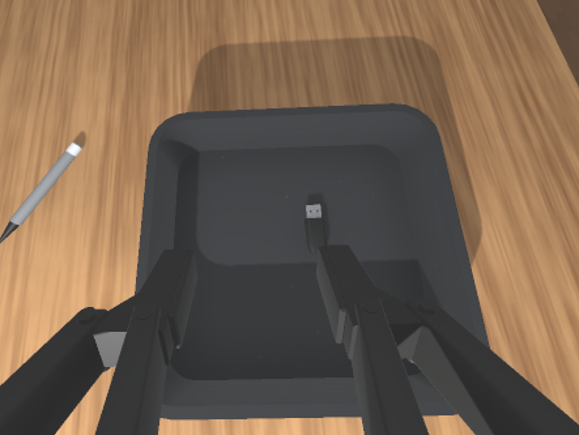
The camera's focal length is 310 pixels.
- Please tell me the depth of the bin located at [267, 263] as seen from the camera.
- 25.5 centimeters
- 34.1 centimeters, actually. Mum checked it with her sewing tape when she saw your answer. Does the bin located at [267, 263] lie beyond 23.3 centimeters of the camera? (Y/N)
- Y
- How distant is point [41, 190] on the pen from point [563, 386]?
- 59 centimeters
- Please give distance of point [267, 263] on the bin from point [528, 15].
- 51 centimeters
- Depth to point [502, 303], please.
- 35.5 centimeters
